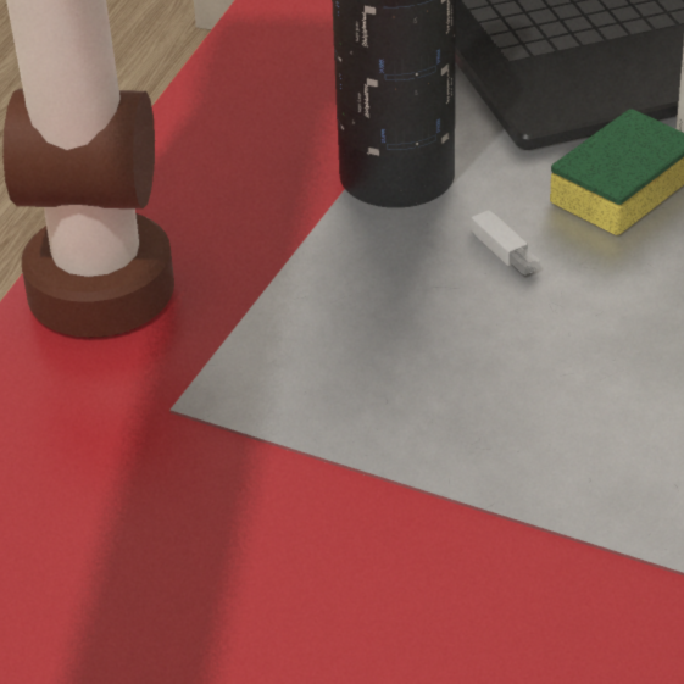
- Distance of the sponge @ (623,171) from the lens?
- about 1199 millimetres
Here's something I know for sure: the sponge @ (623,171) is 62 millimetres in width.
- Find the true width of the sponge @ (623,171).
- 62 millimetres
